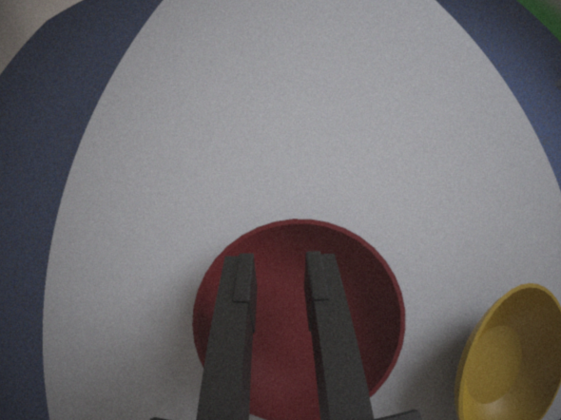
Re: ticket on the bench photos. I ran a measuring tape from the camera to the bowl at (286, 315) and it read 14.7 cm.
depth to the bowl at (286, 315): 14.7 cm.
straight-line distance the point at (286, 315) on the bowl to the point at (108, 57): 219 cm.
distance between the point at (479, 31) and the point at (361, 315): 269.8 cm.
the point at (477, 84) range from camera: 22.4 cm.
